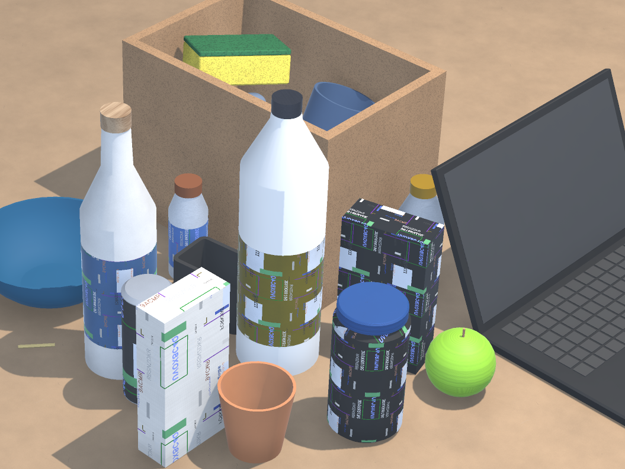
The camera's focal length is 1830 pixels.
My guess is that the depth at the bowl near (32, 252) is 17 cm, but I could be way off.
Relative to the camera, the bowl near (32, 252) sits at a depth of 204 cm.
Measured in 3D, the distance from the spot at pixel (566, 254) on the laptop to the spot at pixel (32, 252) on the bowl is 60 cm.
